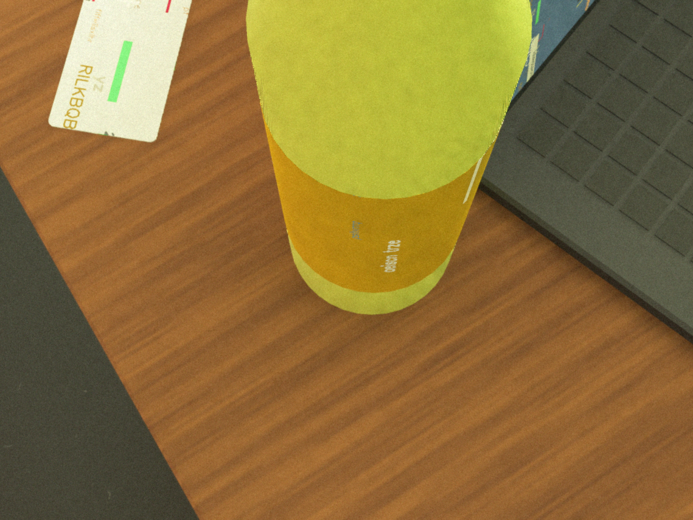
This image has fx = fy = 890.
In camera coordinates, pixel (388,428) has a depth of 0.39 metres.
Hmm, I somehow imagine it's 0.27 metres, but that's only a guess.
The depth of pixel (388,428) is 0.39 metres.
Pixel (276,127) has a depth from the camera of 0.252 metres.
